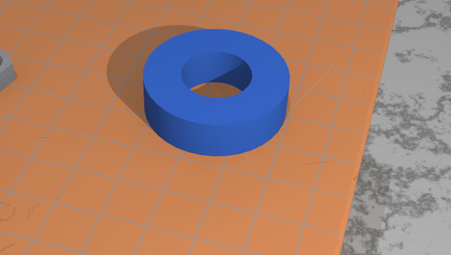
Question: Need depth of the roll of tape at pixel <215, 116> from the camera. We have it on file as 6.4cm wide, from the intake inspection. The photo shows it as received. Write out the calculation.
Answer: Real size = 6.4 cm (as stated)
Edge pixels: (143, 92), (288, 92)
Size in pixels = 288 − 143 = 145 px
Focal length ≈ 830 px
Distance from the camera = focal length × real size ÷ size in pixels = 830 × 6.4 ÷ 145 = 36.6 cm
